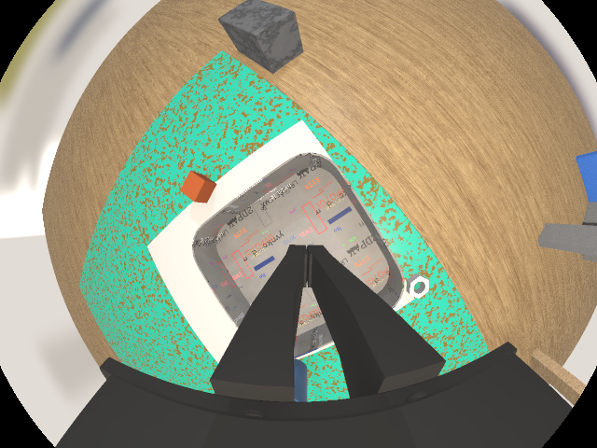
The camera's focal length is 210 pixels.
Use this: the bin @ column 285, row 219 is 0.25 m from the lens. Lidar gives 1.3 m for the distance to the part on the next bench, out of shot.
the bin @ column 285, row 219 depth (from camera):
0.25 m.
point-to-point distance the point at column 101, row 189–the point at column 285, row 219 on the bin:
1.953 m.
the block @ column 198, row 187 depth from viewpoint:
0.237 m.
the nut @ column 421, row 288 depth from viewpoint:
0.223 m.
